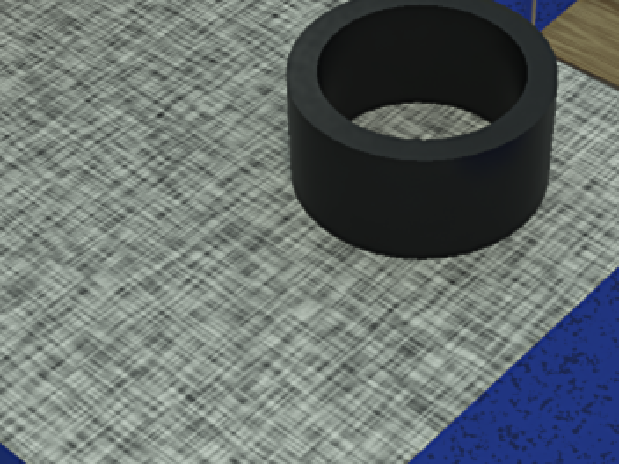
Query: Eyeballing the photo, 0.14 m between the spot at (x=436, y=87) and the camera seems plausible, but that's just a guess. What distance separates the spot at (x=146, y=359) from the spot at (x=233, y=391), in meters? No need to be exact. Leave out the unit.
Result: 0.03
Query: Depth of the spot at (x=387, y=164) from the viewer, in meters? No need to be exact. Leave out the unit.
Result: 0.59
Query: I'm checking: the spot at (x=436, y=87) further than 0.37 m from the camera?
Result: Yes.
